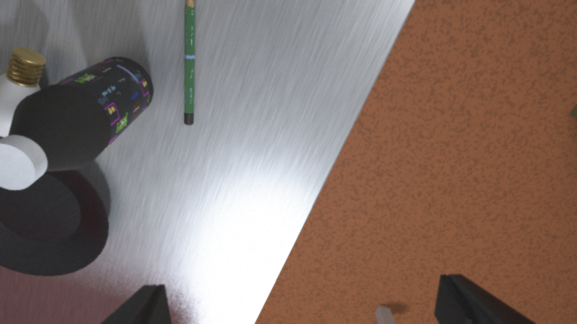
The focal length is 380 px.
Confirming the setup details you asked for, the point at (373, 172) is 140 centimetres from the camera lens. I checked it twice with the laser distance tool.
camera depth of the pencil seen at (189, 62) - 34.2 centimetres
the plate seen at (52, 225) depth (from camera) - 41.9 centimetres
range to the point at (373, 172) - 140 centimetres
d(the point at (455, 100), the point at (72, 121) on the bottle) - 127.4 centimetres
